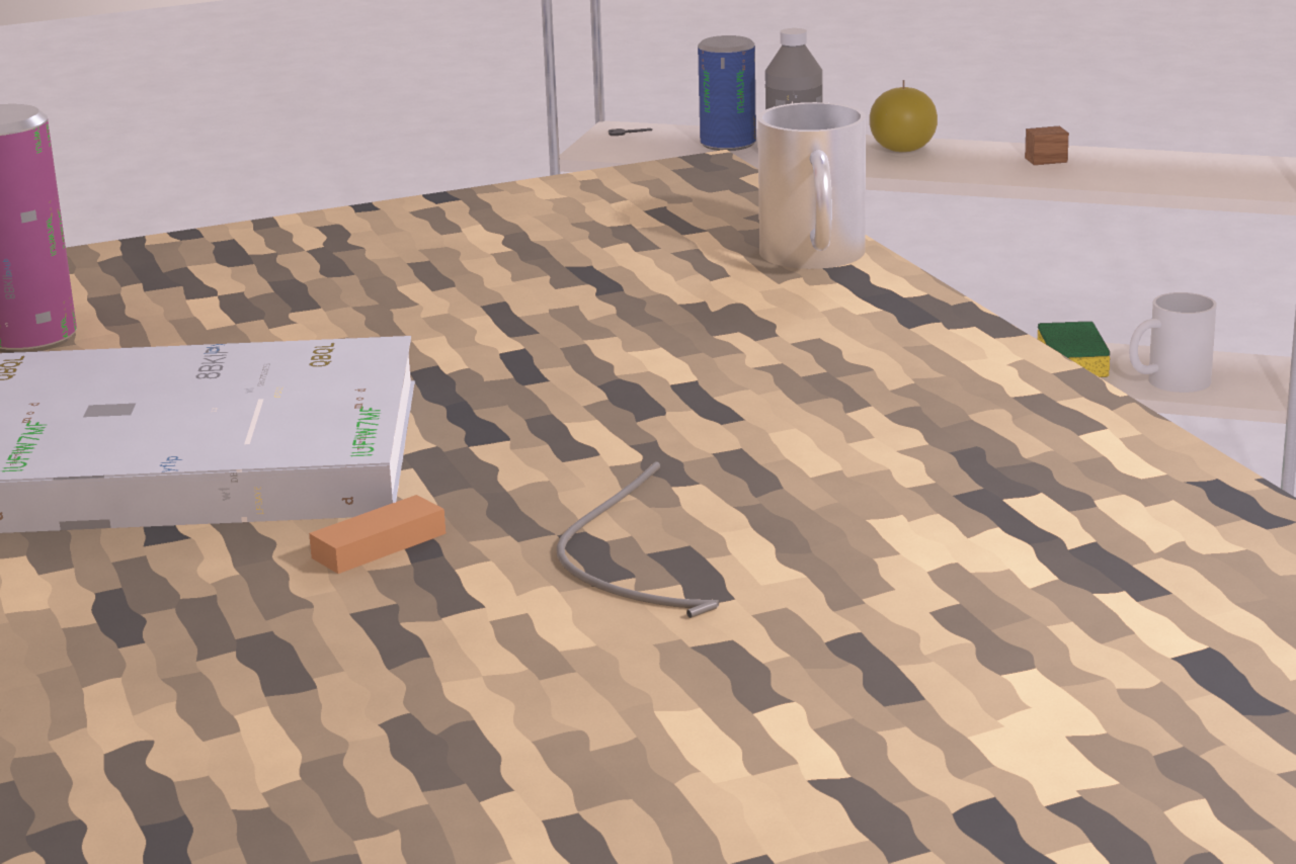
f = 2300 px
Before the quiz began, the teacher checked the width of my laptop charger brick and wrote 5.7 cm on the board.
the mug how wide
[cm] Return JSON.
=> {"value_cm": 6.4}
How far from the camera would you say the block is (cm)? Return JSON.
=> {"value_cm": 104.9}
